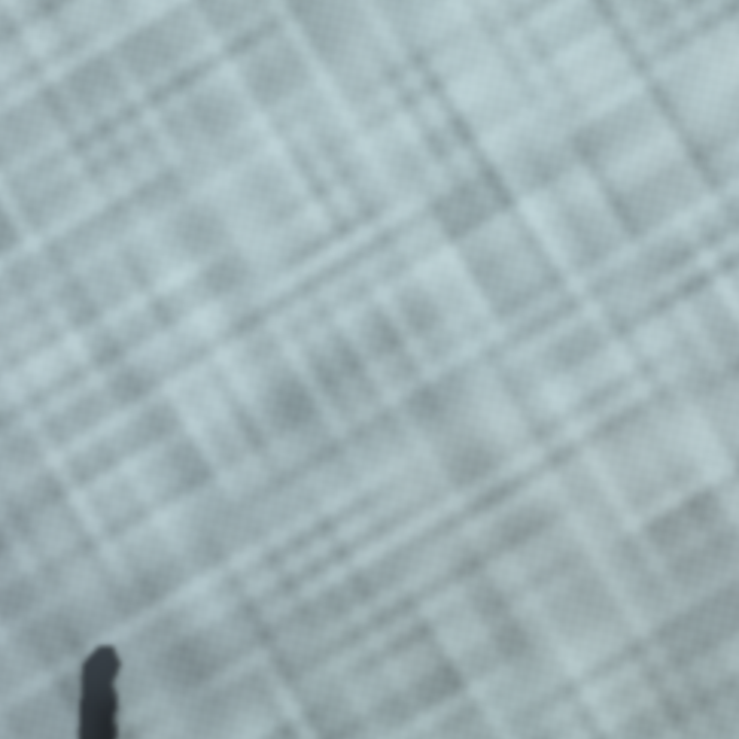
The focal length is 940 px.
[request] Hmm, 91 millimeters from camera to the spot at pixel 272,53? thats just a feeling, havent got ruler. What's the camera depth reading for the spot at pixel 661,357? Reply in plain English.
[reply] 151 millimeters, roughly.
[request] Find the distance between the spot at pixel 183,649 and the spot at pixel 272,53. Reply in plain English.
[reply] Close to 99 millimeters.
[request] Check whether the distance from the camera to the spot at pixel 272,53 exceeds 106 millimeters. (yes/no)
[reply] Yes.
